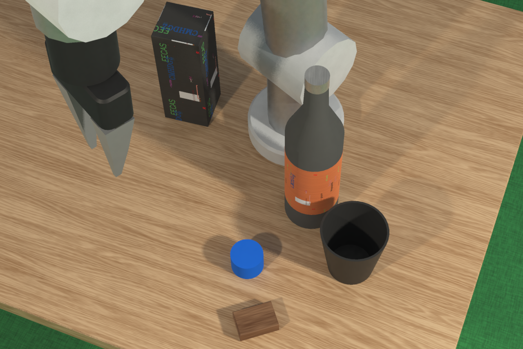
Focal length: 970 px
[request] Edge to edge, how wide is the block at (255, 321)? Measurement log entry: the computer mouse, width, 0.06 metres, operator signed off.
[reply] 0.05 metres
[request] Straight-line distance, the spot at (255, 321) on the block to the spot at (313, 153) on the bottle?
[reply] It comes to 0.24 metres.
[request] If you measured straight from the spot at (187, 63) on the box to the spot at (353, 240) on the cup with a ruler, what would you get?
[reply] approx 0.34 metres
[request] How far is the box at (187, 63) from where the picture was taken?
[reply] It's 1.34 metres away.
